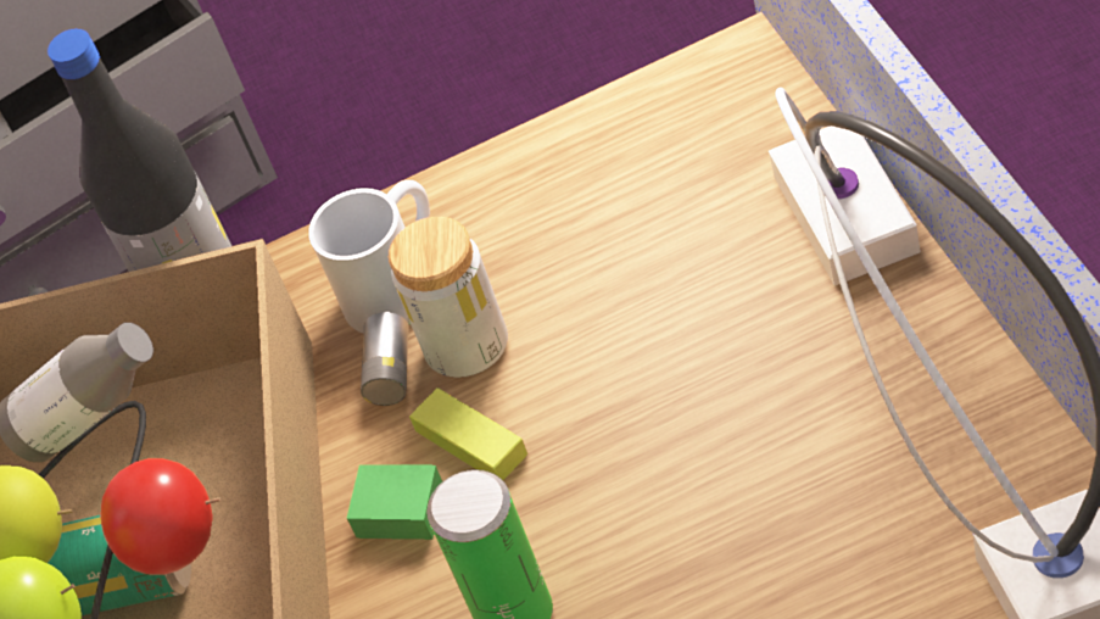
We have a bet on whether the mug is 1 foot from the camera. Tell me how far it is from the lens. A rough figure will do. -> 6 feet
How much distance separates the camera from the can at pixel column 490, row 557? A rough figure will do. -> 5 feet
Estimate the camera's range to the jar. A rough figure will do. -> 5 feet
